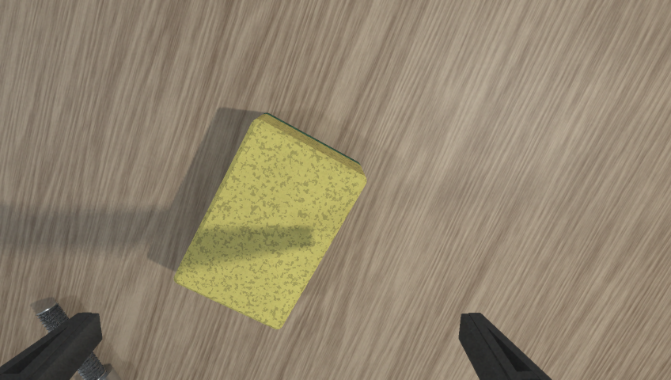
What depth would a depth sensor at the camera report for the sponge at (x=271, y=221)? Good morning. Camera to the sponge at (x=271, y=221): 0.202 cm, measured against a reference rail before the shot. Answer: 0.202 cm can't be right. It looks like about 0.202 metres.
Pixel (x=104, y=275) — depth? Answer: 0.245 metres.
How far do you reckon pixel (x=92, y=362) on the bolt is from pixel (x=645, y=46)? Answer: 0.343 metres.
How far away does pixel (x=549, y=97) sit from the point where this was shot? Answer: 0.228 metres.
